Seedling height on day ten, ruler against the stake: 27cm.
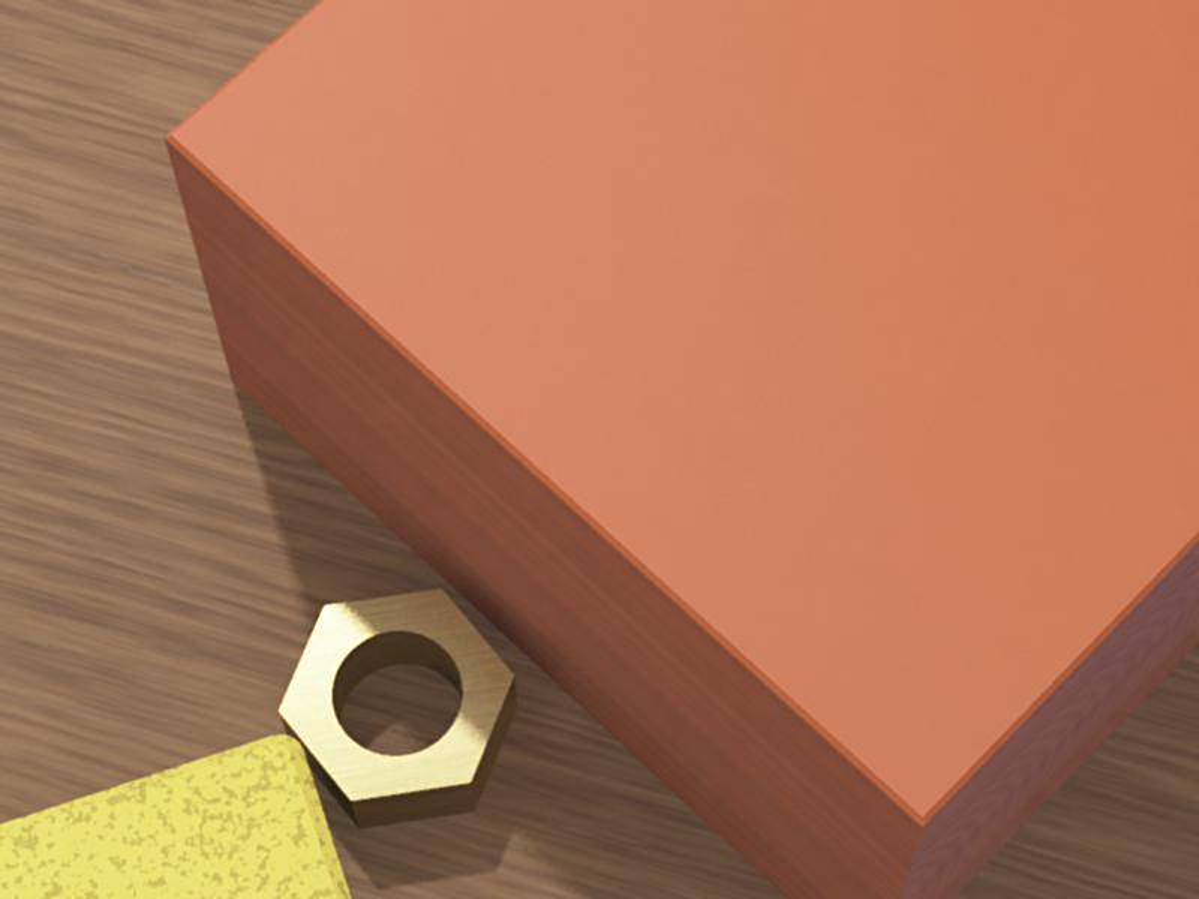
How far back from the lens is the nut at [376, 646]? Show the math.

Physical size ≈ 3.6 cm
Endpoints: (283, 726), (514, 691)
Size in the image = √((514 − 283)² + (726 − 691)²) = 234 px
Focal length ≈ 3400 px
Depth = focal length × physical size ÷ size in the image = 3400 × 3.6 ÷ 234 = 52.3 cm
